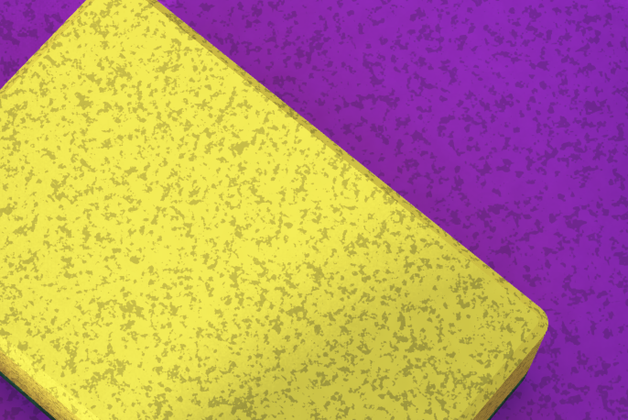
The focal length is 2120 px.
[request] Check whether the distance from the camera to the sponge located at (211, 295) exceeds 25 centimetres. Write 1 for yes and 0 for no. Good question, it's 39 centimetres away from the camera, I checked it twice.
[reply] 1
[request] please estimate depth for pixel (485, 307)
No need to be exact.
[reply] 39 centimetres
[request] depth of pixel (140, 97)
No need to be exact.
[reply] 40 centimetres
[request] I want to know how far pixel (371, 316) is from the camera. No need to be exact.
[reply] 39 centimetres
